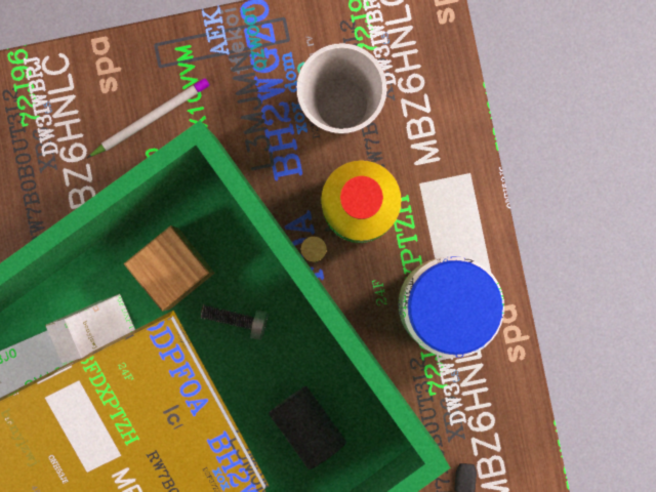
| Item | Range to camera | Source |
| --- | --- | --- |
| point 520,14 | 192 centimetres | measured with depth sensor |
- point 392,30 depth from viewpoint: 106 centimetres
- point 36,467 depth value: 94 centimetres
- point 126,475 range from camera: 94 centimetres
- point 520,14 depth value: 192 centimetres
